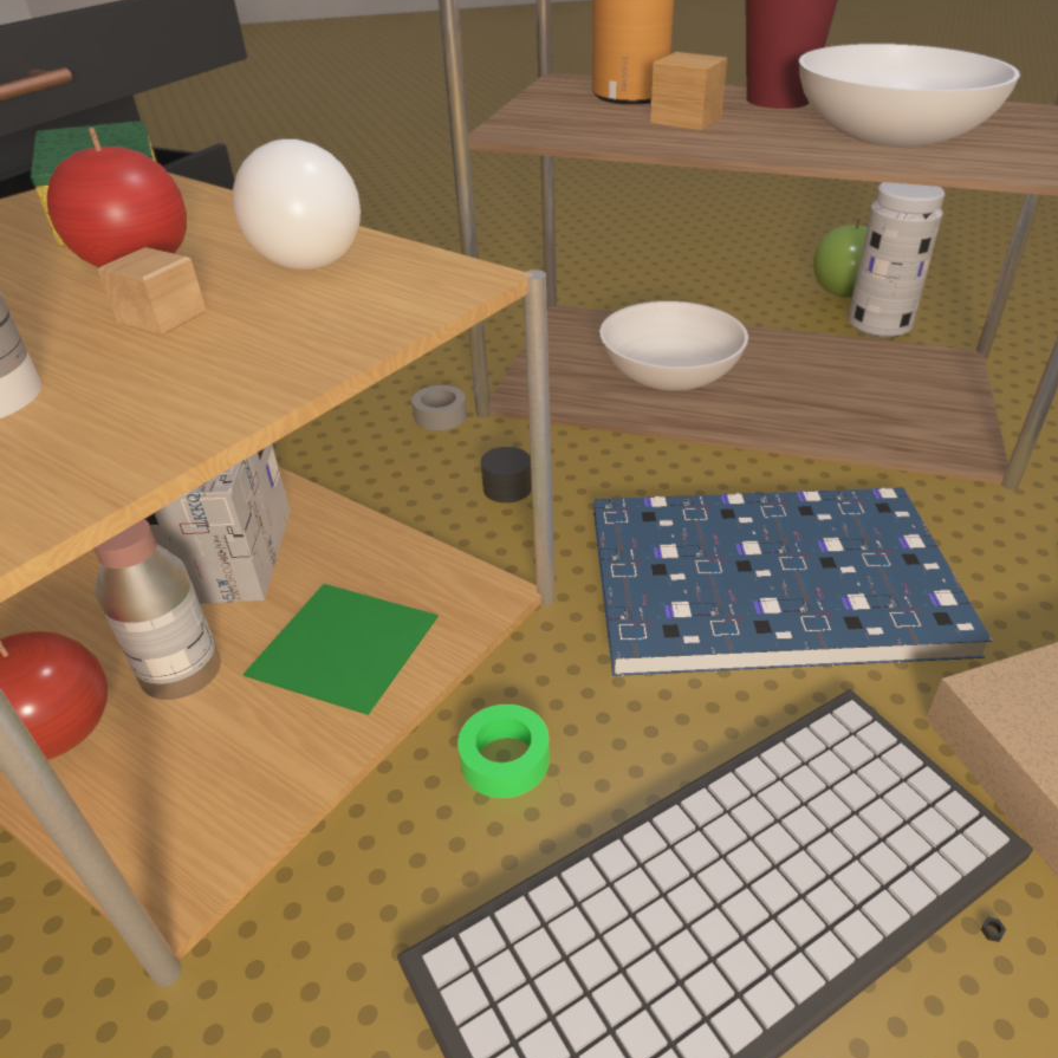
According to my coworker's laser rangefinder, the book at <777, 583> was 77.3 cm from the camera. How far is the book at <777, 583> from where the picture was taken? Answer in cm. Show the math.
Depth ≈ 77.3 cm (your figure)
No estimate is needed, so the answer is 77.3 cm.
